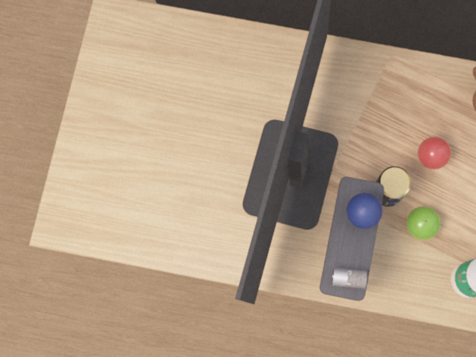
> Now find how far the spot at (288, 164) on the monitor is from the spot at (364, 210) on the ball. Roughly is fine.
about 17 centimeters
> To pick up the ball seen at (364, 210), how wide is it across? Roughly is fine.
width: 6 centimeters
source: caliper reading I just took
6 centimeters
